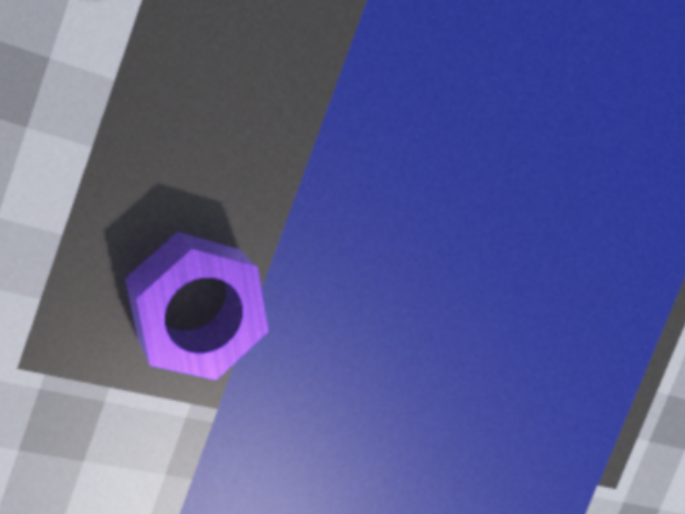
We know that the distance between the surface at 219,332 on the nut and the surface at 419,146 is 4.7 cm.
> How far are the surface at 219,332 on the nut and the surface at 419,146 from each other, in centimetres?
4.7 cm
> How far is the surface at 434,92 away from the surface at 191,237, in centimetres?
Roughly 4.9 cm
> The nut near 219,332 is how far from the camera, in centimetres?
Roughly 15.4 cm
